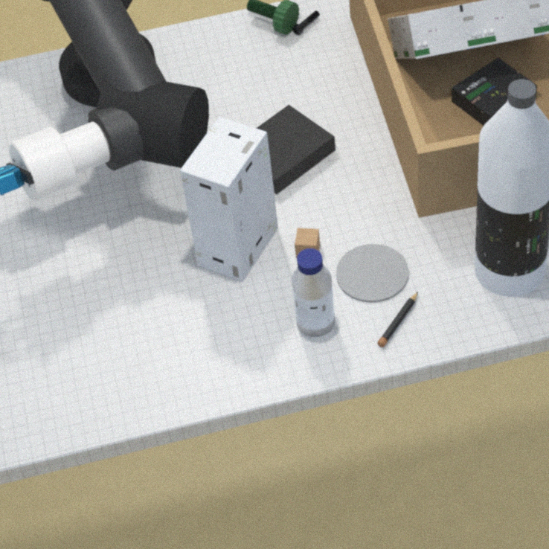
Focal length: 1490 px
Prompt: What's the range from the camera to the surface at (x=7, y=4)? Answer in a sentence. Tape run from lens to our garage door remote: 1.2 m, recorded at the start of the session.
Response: The range from the camera to the surface at (x=7, y=4) is 3.46 m.

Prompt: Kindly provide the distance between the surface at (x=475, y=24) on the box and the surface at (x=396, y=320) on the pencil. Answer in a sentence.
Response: The surface at (x=475, y=24) on the box and the surface at (x=396, y=320) on the pencil are 0.42 m apart.

